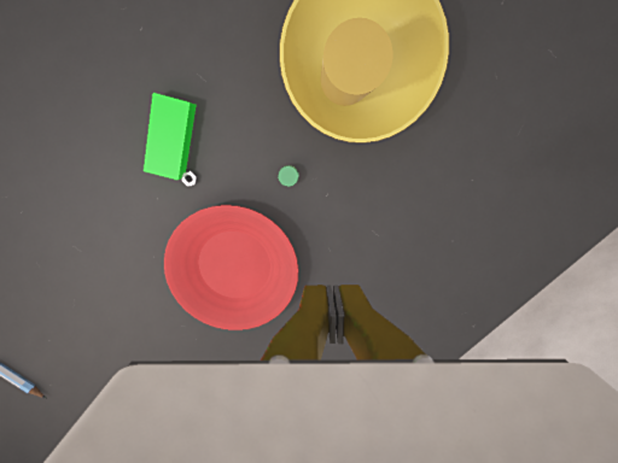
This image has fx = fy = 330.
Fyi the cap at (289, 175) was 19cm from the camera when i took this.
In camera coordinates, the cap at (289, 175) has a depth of 19cm.
